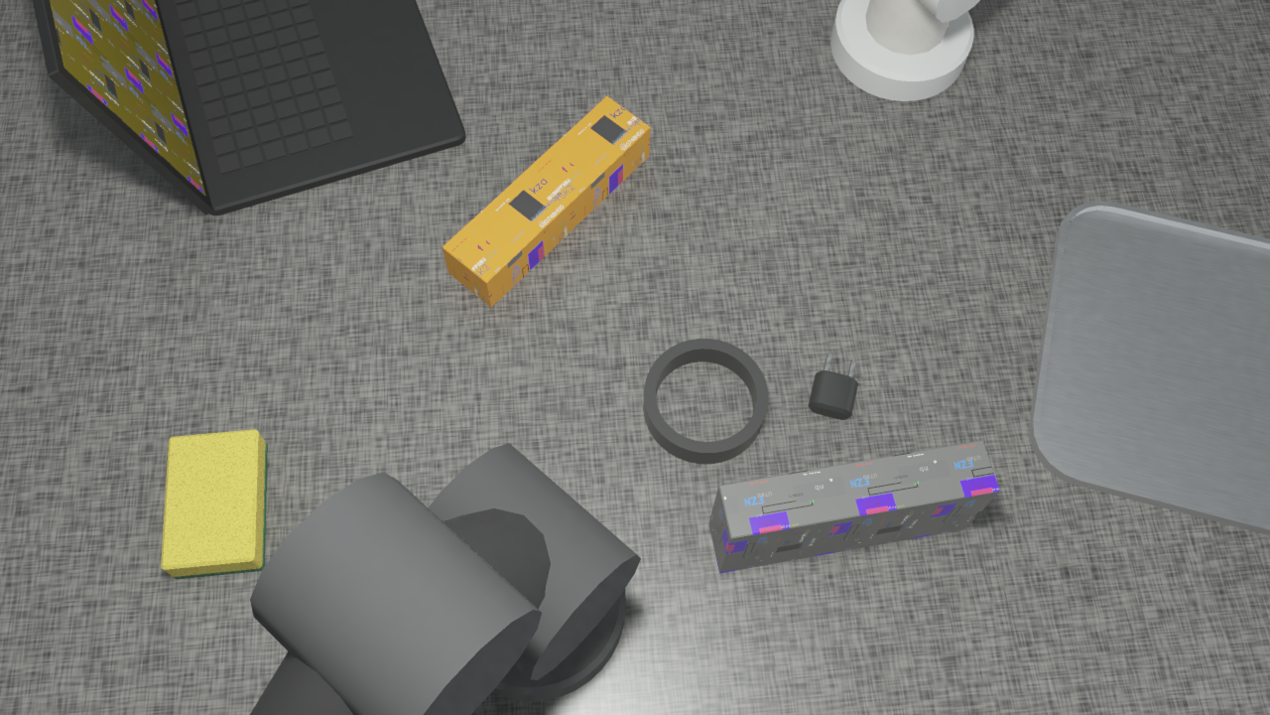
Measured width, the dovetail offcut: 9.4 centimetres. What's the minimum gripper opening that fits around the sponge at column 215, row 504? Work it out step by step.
Distance from the camera ~ 84.3 cm
Edge pixels: (165, 502), (265, 505)
Size in pixels = sqrt((265 - 165)**2 + (505 - 502)**2) = 100 px
Focal length ~ 1190 px
Actual size = distance from the camera * size in pixels / focal length = 84.3 * 100 / 1190 = 7.1 cm
